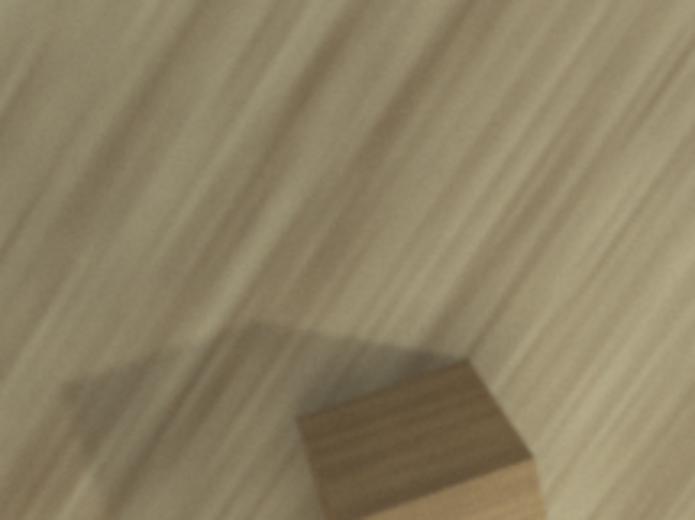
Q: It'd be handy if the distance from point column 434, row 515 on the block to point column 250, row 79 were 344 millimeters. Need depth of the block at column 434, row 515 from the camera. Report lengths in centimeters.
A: 20.6 cm.
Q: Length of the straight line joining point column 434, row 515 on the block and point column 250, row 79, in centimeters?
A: 6.9 cm.
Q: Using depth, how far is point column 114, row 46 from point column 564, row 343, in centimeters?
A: 9.1 cm.
